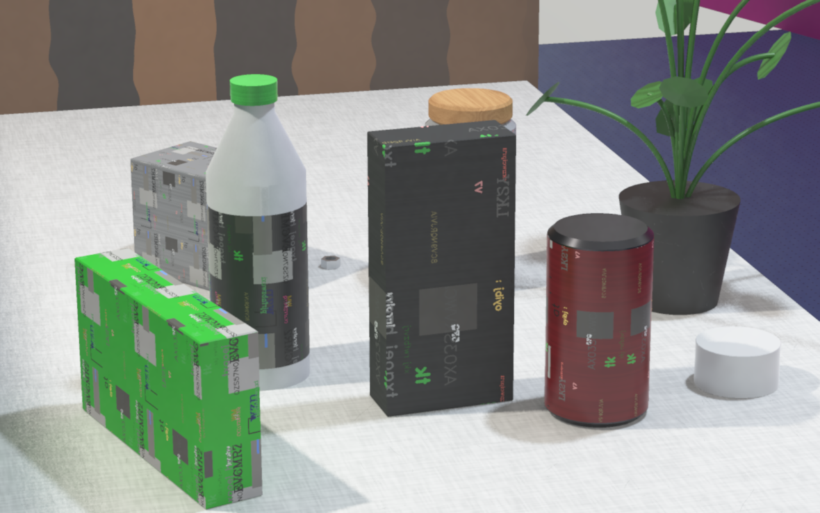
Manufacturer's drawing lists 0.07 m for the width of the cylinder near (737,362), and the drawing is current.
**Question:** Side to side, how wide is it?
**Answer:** 0.07 m

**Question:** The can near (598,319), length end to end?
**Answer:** 0.17 m

